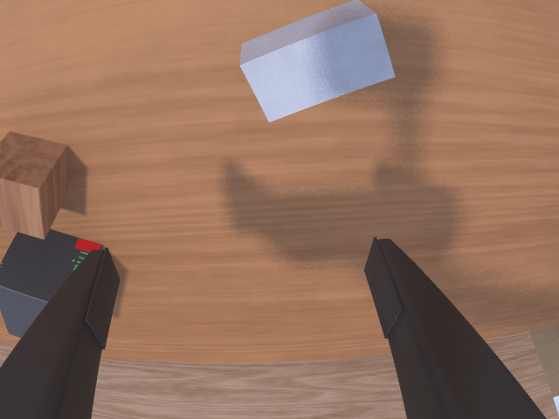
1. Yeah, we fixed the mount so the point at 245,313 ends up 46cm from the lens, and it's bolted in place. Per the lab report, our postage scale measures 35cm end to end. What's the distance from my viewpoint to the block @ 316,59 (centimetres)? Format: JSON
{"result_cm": 20.5}
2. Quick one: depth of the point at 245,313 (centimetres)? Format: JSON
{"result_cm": 46}
